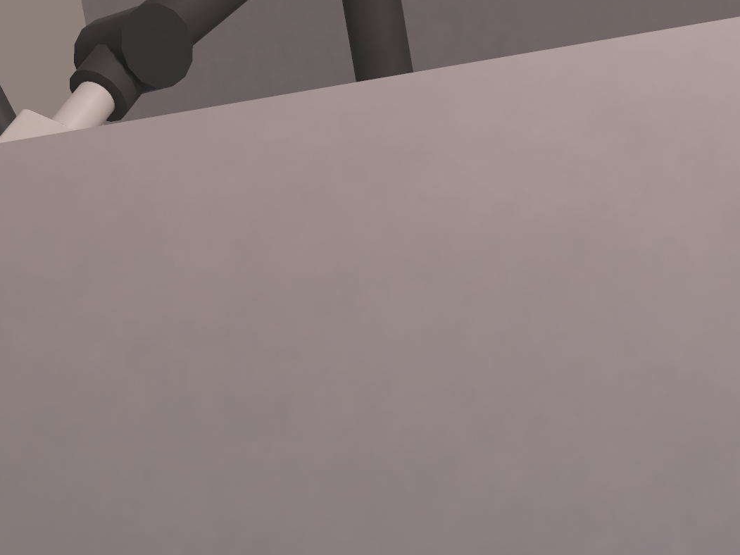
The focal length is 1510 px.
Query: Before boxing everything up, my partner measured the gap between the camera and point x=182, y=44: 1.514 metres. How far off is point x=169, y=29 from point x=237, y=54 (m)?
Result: 4.853 metres
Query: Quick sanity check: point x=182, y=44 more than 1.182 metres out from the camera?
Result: yes
